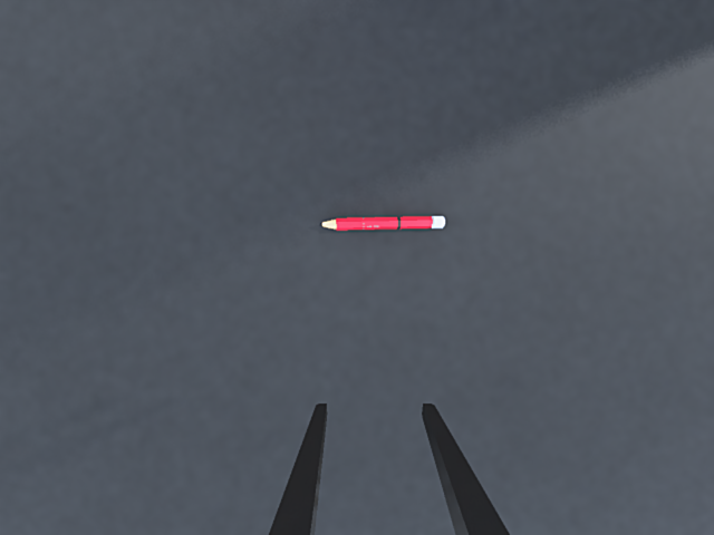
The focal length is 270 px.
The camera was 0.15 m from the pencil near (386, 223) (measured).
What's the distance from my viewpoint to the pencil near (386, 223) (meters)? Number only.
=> 0.15
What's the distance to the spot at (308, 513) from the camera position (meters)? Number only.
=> 0.06
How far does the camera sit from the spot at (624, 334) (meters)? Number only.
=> 0.18
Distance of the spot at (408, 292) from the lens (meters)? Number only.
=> 0.17
